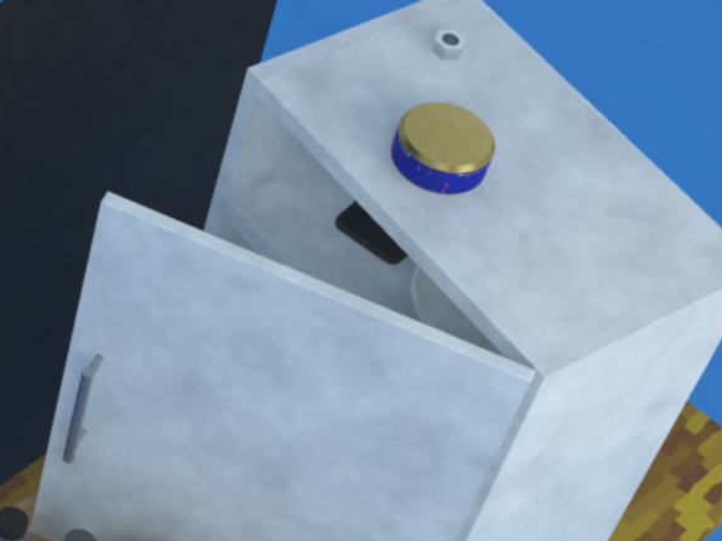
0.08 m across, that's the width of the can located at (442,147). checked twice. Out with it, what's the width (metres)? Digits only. 0.08
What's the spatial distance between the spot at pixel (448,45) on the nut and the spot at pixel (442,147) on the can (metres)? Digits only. 0.15
